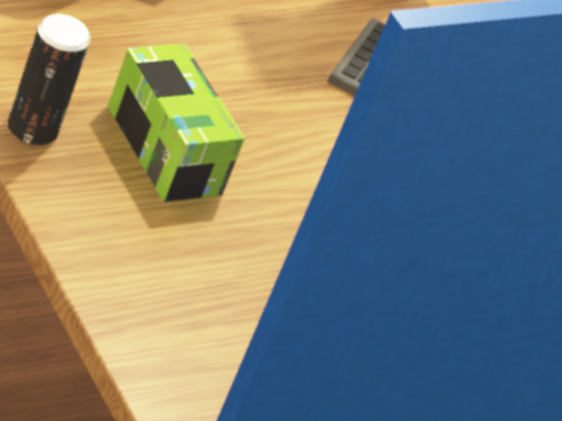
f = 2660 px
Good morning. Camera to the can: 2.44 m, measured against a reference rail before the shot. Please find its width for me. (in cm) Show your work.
Depth ≈ 244.0 cm (your figure)
Endpoints: (24, 72), (73, 88)
Apparent span = √((73 − 24)² + (88 − 72)²) = 52 px
True span = depth × apparent span / focal length = 244.0 × 52 / 2660 = 4.8 cm
